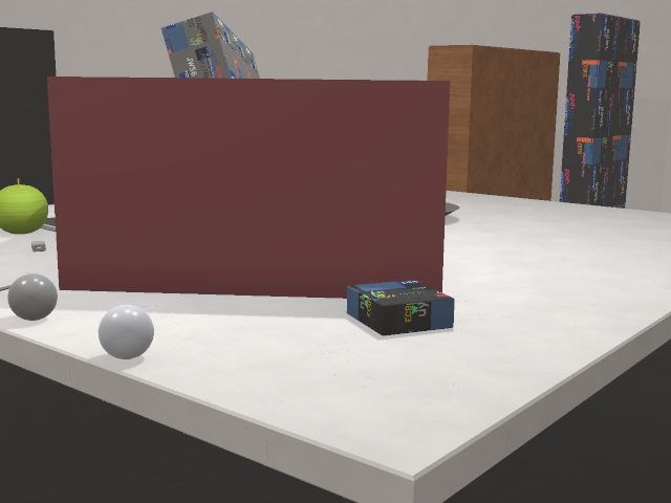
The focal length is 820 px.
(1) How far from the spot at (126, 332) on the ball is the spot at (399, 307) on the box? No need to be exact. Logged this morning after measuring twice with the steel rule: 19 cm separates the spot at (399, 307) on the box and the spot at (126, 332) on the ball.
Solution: 19 cm.
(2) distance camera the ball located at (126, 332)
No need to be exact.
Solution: 51 cm.
